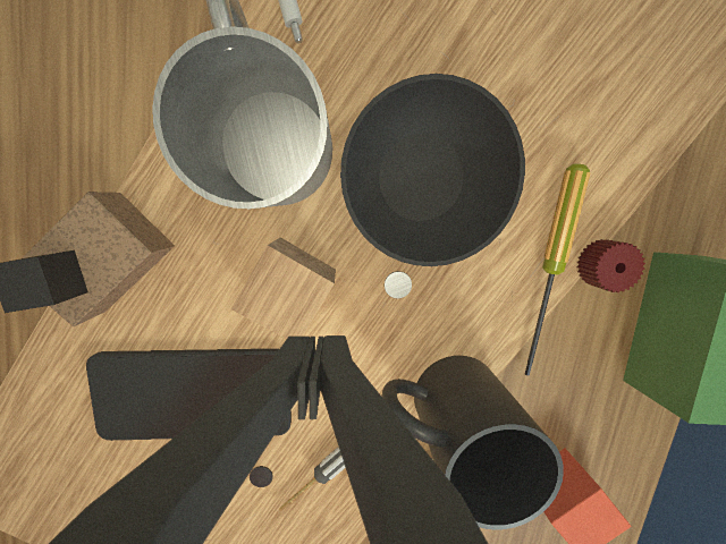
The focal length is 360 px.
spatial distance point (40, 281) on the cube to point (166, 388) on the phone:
11.1 cm.
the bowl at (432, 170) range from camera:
25 cm.
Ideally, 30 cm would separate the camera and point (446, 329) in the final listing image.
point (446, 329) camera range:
27.8 cm.
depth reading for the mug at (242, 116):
23.7 cm.
